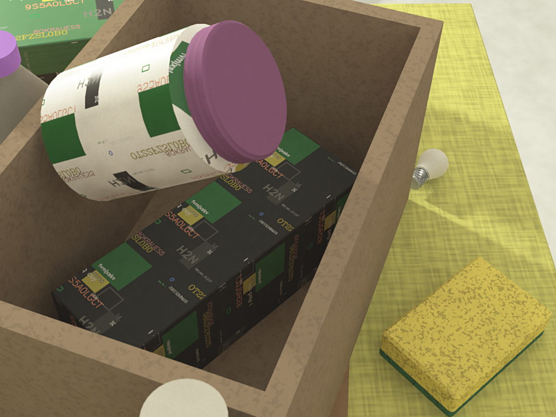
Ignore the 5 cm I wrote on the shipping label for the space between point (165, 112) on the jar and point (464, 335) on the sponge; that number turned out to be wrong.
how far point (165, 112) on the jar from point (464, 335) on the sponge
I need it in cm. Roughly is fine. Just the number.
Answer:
26
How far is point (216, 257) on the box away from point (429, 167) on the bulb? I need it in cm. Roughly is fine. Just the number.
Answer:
22
